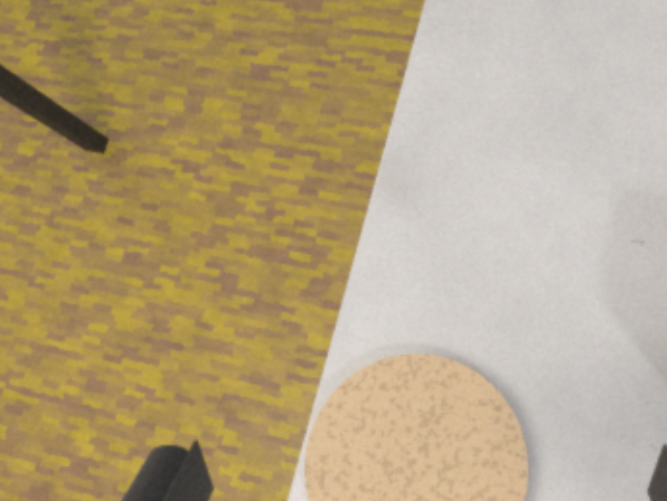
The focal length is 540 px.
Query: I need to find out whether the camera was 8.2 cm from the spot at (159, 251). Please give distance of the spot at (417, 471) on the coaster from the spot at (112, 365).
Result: A straight line from the spot at (417, 471) on the coaster to the spot at (112, 365) would be 115.6 cm long.
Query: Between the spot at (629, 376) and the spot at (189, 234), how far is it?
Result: The spot at (189, 234) and the spot at (629, 376) are 116.3 cm apart.
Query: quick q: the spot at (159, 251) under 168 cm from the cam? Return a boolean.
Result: True
